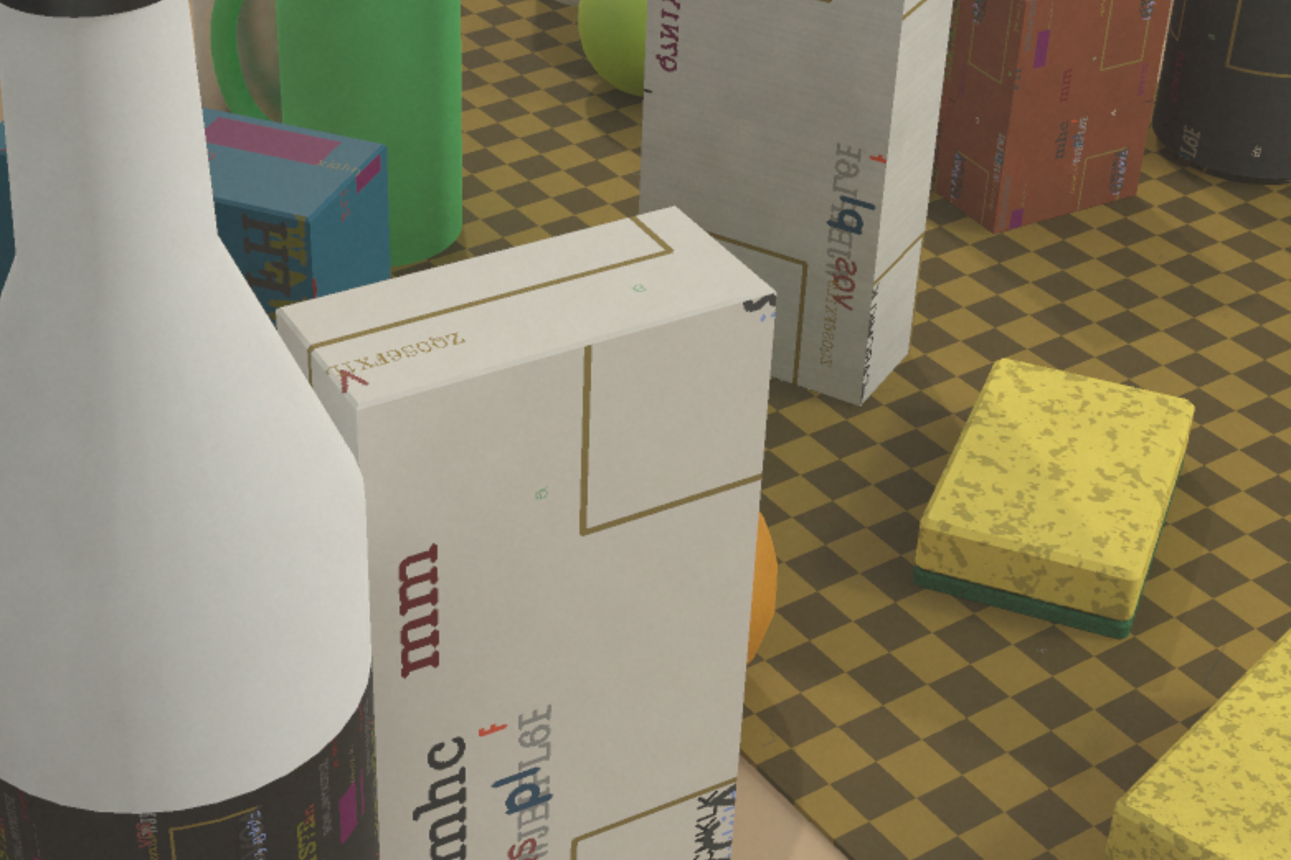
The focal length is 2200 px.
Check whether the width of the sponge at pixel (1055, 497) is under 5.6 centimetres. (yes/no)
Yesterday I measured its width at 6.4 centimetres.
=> no
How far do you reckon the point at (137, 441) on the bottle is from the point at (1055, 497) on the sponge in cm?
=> 37.5
